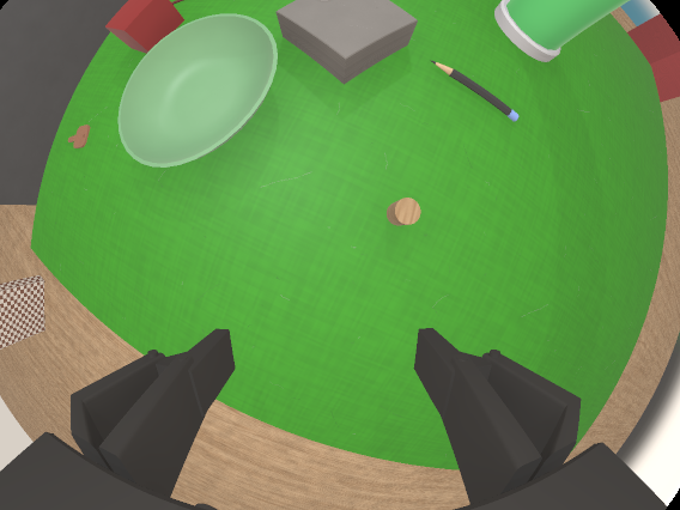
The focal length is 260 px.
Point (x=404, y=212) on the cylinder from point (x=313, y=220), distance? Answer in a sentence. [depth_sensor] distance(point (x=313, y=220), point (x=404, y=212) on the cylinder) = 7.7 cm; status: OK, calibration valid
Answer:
The vector from point (x=404, y=212) on the cylinder to point (x=313, y=220) has a length of 7.7 cm.
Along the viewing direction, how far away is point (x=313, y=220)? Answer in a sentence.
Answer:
Relative to the camera, point (x=313, y=220) sits at a depth of 21.9 cm.
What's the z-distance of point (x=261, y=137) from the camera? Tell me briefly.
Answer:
Along the camera's viewing axis, point (x=261, y=137) is 21 cm out.
